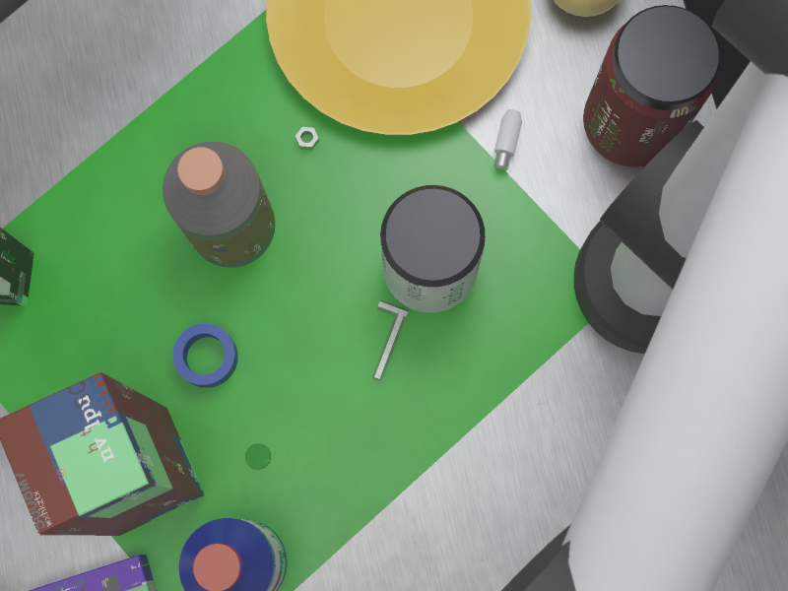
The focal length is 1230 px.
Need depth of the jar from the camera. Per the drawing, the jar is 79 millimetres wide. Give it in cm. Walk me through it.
Actual span = 7.9 cm (your figure)
Edge pixels: (604, 55), (695, 115)
Span in the image = √((695 - 604)² + (115 - 55)²) = 109 px
Distance = focal length · actual span / span in the image = 1230 · 7.9 / 109 = 89.1 cm
